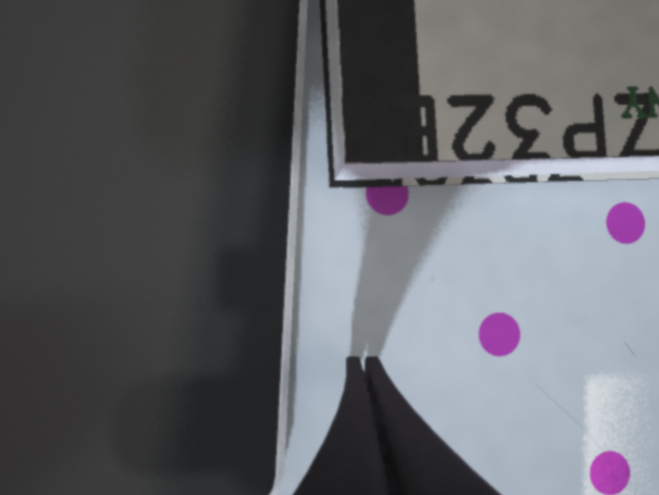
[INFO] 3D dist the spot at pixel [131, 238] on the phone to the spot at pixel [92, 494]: 58 mm.
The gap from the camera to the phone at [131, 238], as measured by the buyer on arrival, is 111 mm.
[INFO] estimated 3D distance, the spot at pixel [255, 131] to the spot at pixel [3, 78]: 59 mm.
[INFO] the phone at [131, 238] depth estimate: 111 mm.
